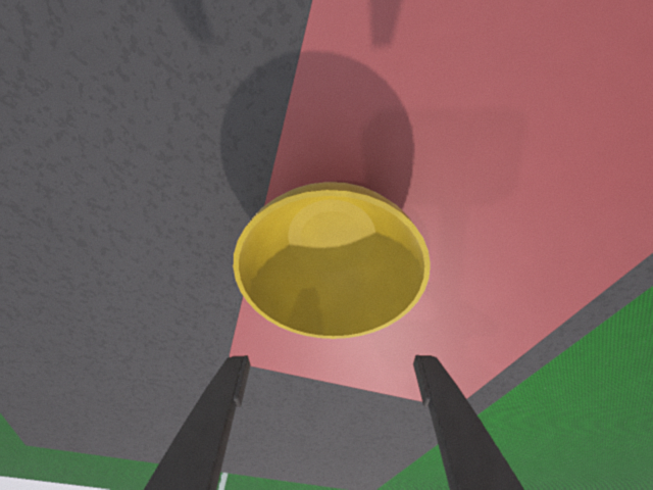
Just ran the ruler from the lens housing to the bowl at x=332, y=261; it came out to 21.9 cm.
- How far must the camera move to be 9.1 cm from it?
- 12.8 cm
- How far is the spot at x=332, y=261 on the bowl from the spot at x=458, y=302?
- about 11.6 cm
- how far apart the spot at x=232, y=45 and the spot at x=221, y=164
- about 6.4 cm
